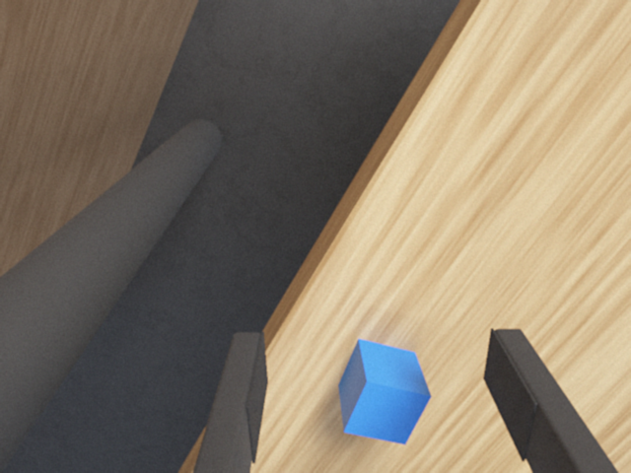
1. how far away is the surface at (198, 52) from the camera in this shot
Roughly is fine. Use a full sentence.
The range from the camera to the surface at (198, 52) is 38 in.
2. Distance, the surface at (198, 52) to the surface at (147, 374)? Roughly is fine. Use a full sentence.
The surface at (198, 52) and the surface at (147, 374) are 35 in apart.
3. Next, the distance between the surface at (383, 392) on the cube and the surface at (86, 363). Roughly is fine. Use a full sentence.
In the real scene, the surface at (383, 392) on the cube and the surface at (86, 363) are separated by 52 in, point to point.
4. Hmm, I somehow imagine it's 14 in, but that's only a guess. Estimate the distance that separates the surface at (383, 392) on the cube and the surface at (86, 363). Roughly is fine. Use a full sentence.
The straight-line distance between the surface at (383, 392) on the cube and the surface at (86, 363) is 52 in.
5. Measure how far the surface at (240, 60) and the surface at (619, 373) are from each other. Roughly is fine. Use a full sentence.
Measured in 3D, the distance from the surface at (240, 60) to the surface at (619, 373) is 37 in.
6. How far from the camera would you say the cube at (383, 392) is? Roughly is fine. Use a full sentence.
The z-distance from the camera to the cube at (383, 392) is 8 in.
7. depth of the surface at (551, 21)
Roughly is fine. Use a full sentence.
The camera is separated from the surface at (551, 21) by 7 in.
